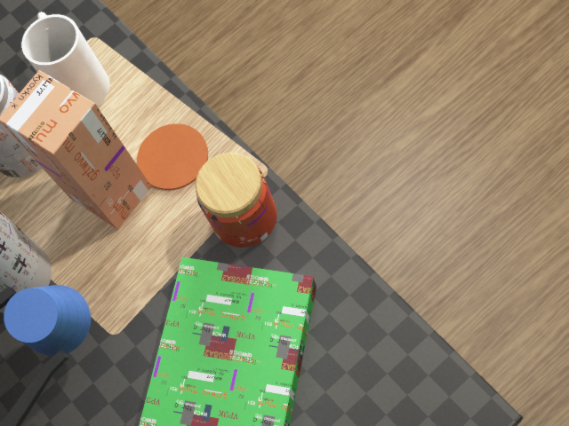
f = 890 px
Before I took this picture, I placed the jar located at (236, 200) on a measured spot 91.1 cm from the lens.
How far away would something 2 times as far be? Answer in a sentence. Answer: It works out to 182.2 cm.
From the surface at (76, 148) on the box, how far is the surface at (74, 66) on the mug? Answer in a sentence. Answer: I get 18.1 cm.
